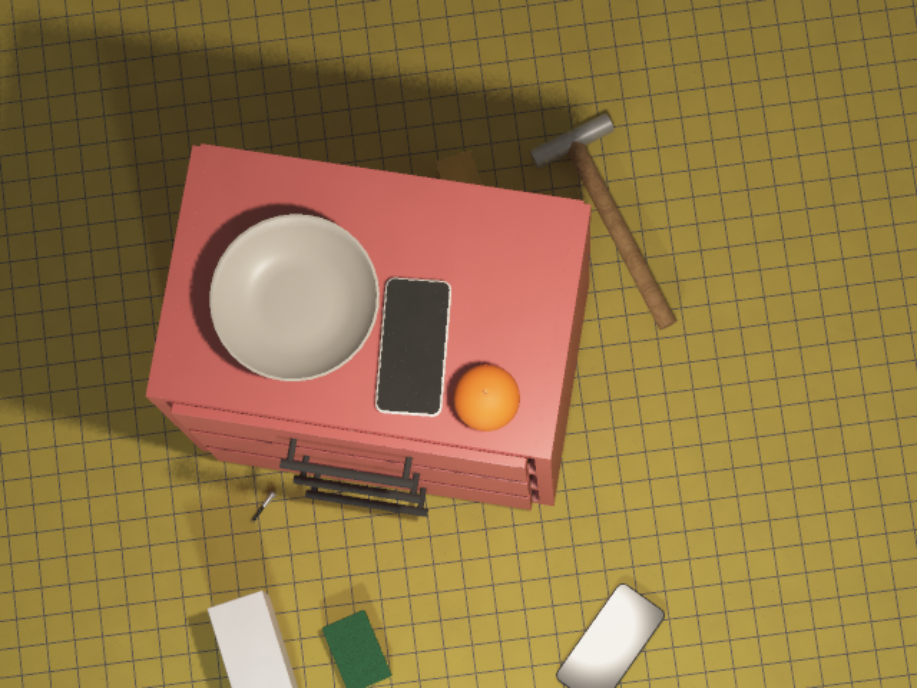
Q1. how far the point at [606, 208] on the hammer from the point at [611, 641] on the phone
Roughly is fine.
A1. About 0.6 metres apart.

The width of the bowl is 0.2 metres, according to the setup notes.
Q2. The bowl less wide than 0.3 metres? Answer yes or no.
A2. Yes.

